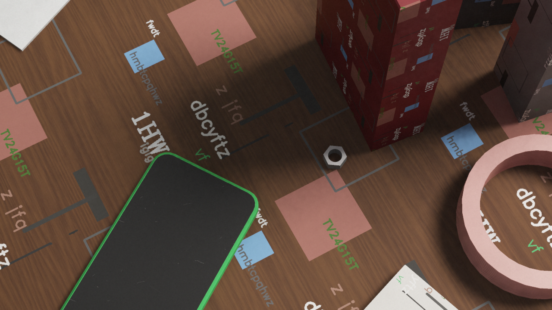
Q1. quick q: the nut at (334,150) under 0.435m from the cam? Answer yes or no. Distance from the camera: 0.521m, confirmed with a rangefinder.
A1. no

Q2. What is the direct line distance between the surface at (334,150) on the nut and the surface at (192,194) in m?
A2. 0.072m

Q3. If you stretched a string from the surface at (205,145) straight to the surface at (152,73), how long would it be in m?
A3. I get 0.048m.

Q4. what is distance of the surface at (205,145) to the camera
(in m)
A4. The camera is 0.526m from the surface at (205,145).

